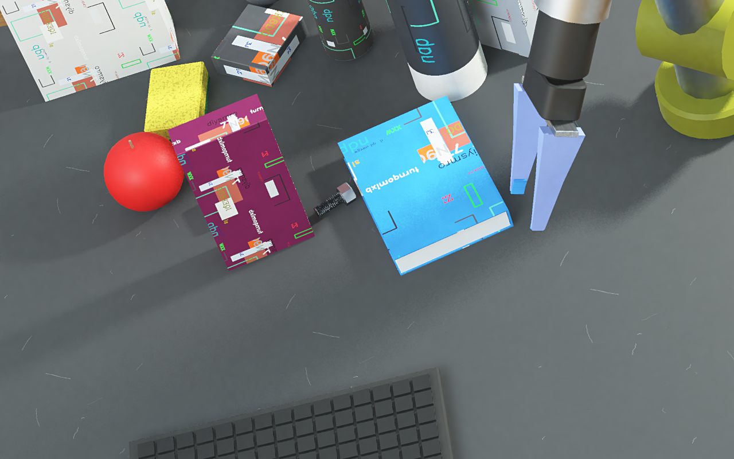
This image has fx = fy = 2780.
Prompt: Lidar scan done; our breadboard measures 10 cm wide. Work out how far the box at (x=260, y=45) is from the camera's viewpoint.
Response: About 289 cm

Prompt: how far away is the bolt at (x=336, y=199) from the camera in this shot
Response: About 275 cm

